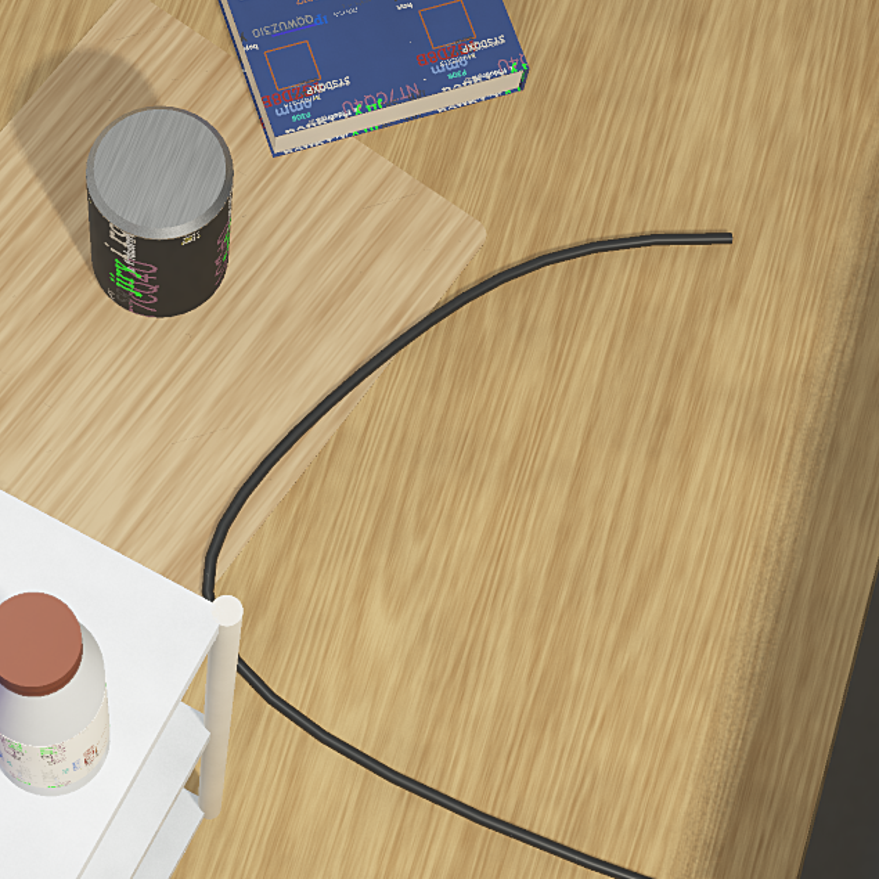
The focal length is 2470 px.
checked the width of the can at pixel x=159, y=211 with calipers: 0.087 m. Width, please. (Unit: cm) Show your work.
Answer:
Actual size = 8.7 cm (given)
No estimate is needed, so the answer is 8.7 cm.
